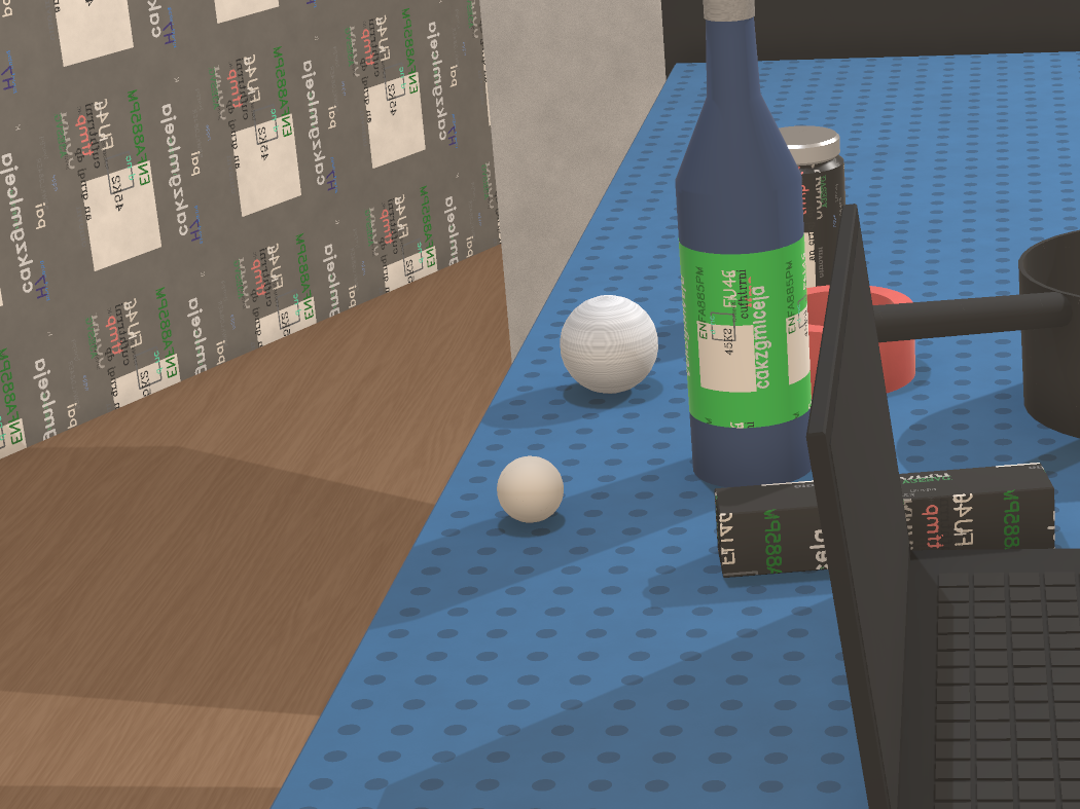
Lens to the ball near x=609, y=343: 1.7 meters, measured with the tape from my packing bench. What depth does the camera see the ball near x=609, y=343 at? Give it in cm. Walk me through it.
Distance from the camera ≈ 170.0 cm, as given
No estimate is needed, so the answer is 170.0 cm.
